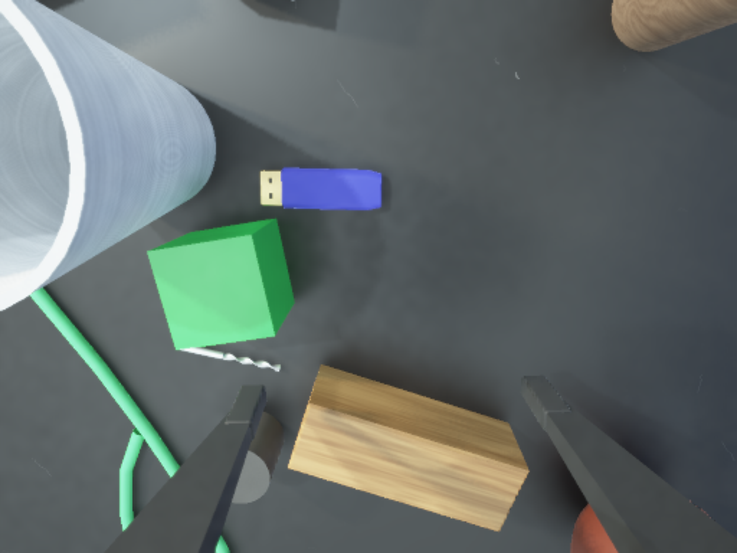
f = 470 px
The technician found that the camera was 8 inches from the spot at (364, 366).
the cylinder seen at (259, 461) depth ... 7 inches.
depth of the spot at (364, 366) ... 8 inches.
